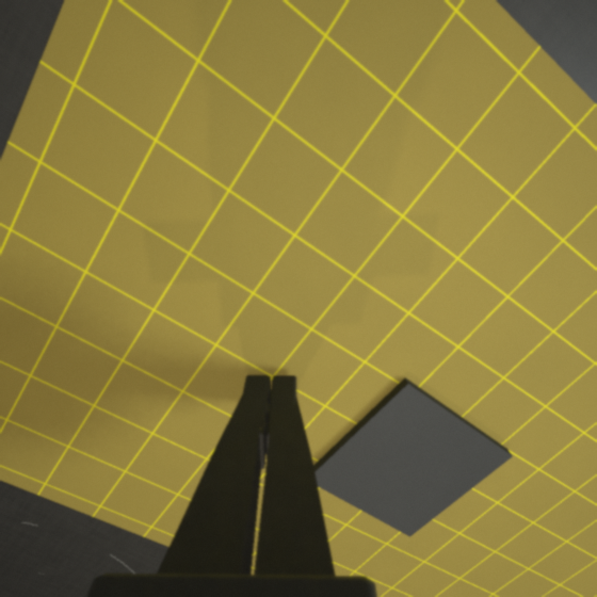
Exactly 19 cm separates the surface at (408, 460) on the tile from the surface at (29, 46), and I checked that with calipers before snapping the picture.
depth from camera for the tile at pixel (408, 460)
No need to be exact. The z-distance from the camera to the tile at pixel (408, 460) is 17 cm.
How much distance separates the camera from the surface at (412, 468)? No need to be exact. The camera depth at the surface at (412, 468) is 17 cm.
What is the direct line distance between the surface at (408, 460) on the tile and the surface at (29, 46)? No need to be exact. Taking depth into account, the surface at (408, 460) on the tile and the surface at (29, 46) are 19 cm apart.
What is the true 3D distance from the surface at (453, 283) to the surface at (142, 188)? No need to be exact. Taking depth into account, the surface at (453, 283) and the surface at (142, 188) are 11 cm apart.
